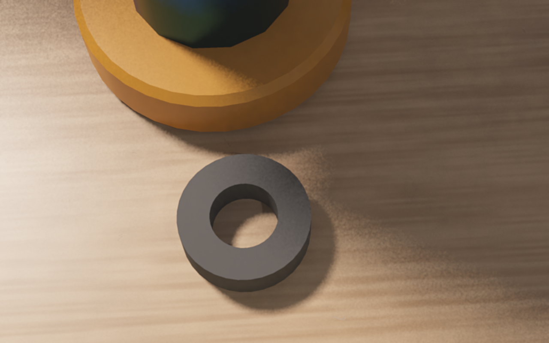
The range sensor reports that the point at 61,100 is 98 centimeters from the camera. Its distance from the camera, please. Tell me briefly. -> Depth: 98 centimeters.
